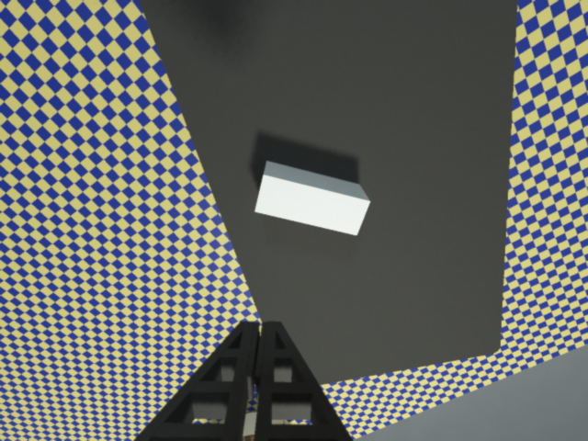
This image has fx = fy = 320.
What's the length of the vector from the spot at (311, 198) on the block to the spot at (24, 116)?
210 mm

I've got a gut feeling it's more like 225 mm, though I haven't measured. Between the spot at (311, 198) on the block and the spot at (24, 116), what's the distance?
210 mm

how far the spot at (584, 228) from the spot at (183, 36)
346 mm

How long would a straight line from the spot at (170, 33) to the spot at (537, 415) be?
2427 mm

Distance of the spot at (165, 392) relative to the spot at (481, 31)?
430 mm

